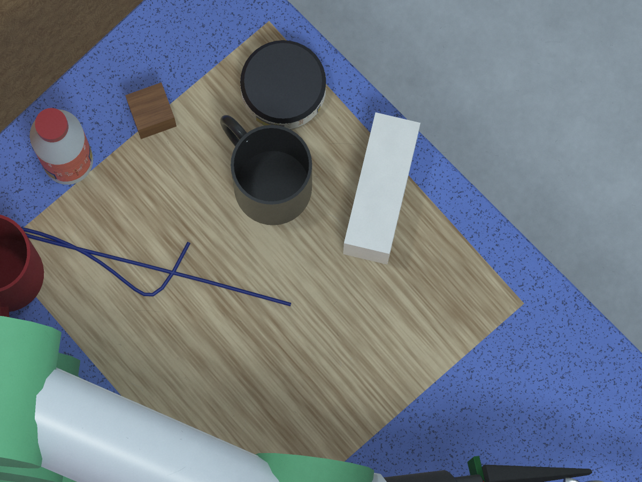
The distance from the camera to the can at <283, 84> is 2.3 m.
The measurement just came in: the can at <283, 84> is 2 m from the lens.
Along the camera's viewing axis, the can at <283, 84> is 2 m out.
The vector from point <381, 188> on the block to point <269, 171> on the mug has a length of 0.1 m.
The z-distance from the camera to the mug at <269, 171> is 2 m.
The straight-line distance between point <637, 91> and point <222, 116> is 0.8 m.
